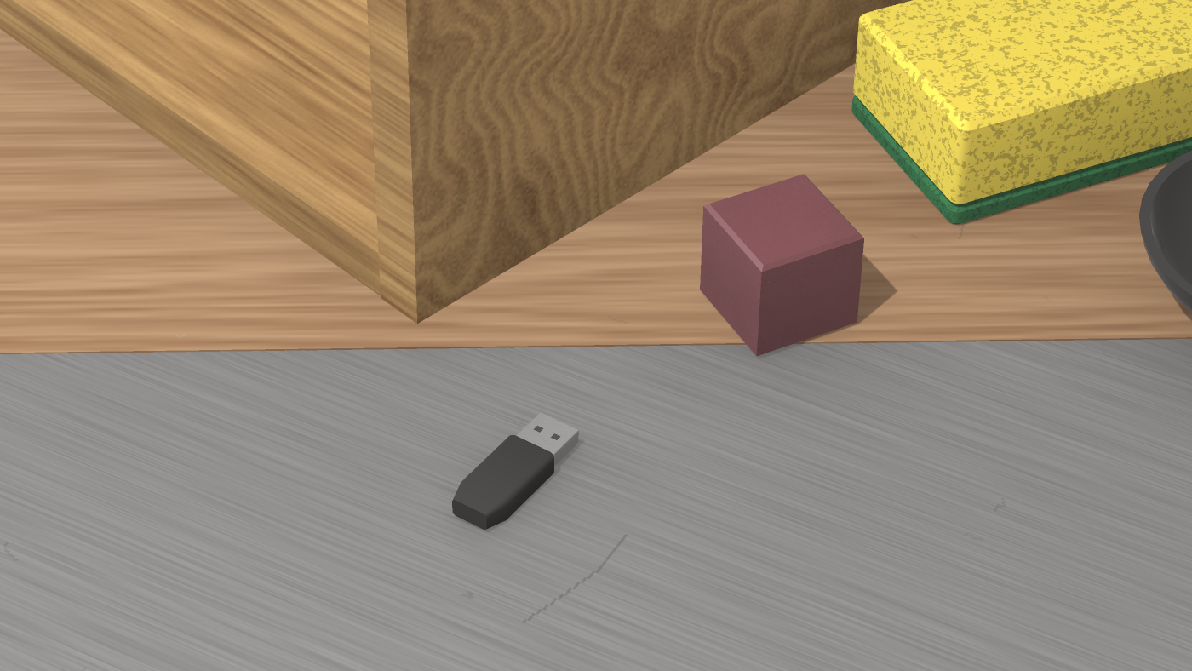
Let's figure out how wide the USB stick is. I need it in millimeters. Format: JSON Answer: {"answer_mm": 15}
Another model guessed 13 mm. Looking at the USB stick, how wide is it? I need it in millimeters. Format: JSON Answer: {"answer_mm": 15}
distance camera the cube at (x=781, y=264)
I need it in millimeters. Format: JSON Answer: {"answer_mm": 786}
